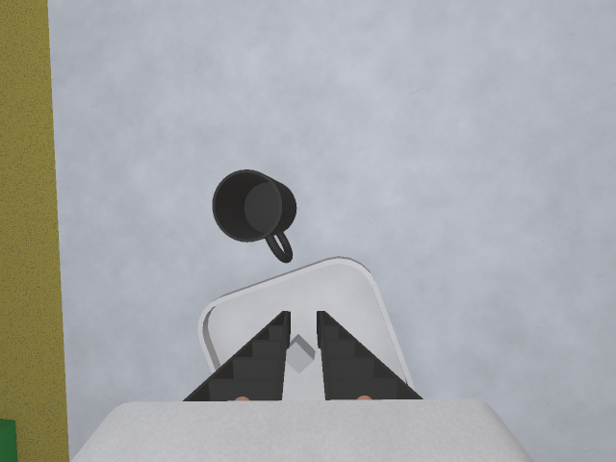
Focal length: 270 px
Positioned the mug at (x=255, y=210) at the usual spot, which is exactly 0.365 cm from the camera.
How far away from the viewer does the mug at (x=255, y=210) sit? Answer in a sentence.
0.365 cm can't be right. It looks like about 0.365 m.
